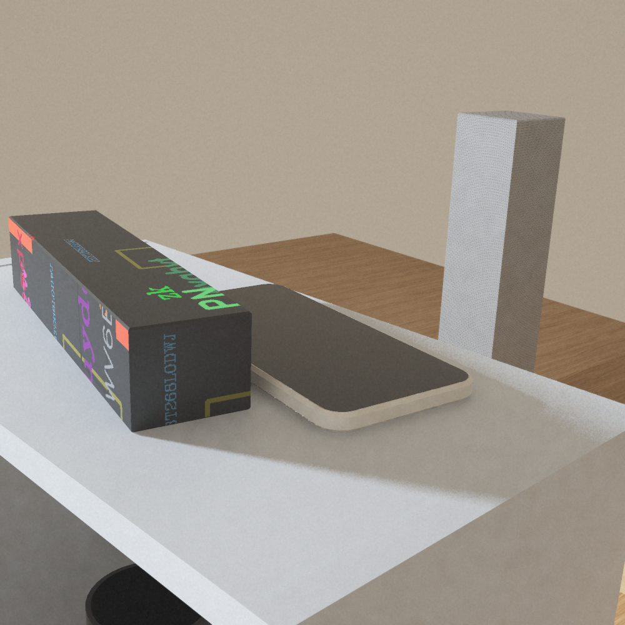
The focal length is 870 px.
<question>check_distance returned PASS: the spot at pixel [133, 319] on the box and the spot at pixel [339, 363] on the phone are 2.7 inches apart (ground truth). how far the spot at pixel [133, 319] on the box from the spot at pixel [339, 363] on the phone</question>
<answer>From what you told me, 2.7 inches.</answer>
